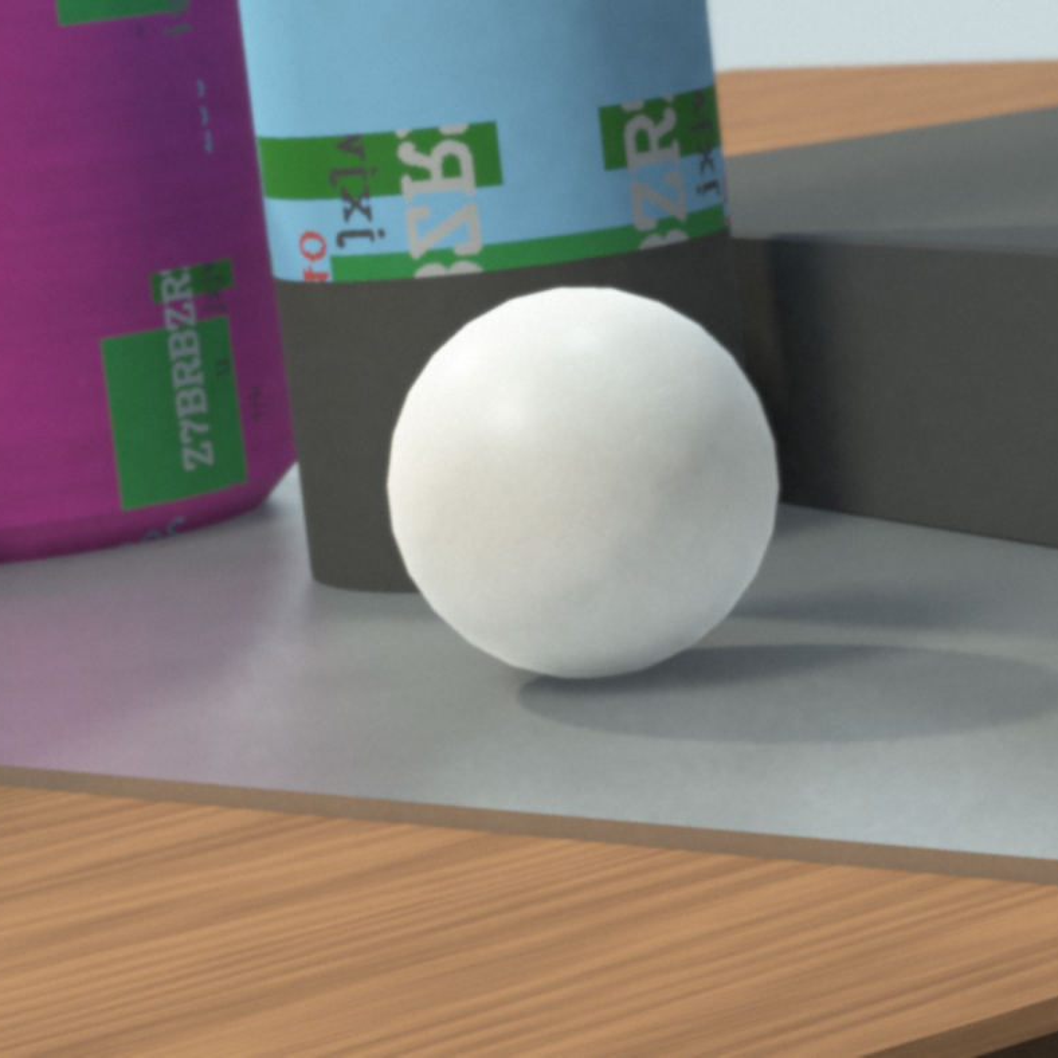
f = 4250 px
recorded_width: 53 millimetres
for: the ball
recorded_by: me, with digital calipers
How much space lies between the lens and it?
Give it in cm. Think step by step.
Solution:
True size: about 5.3 cm (given)
Edges: (388, 483), (776, 483)
Apparent size = 776 - 388 = 388 px
Depth = focal length * true size / apparent size = 4250 * 5.3 / 388 = 58.1 cm
